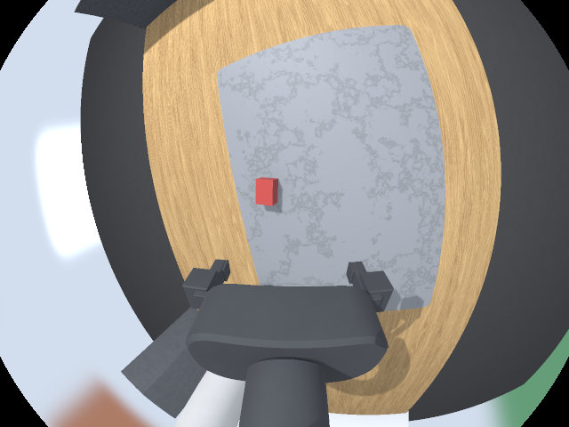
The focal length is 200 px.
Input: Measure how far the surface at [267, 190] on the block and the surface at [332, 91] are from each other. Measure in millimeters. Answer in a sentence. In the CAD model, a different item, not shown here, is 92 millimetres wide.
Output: I get 196 millimetres.
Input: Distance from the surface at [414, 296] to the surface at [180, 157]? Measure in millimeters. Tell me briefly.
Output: roughly 588 millimetres
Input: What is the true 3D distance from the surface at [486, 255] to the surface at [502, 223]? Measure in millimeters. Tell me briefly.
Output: ~1201 millimetres
